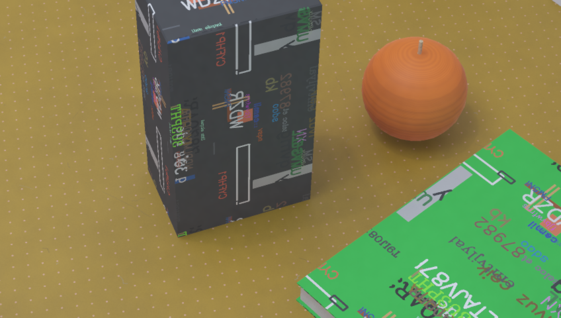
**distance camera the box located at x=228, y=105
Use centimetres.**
72 cm

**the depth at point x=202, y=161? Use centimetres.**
74.5 cm

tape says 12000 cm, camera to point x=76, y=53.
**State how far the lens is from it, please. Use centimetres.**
12000 cm can't be right. It looks like about 89.5 cm.

